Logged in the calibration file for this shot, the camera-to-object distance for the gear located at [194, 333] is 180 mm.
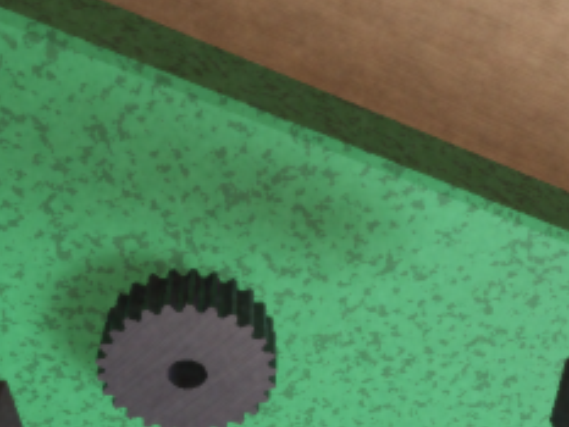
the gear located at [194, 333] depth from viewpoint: 180 mm
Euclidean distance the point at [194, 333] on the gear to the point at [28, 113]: 66 mm
